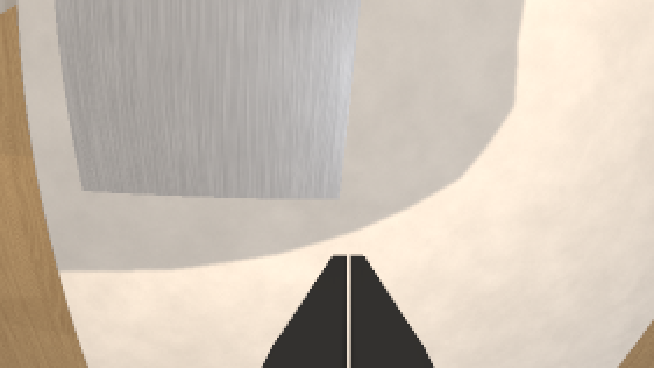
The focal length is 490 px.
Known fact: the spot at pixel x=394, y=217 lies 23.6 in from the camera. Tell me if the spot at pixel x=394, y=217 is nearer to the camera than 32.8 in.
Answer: Yes
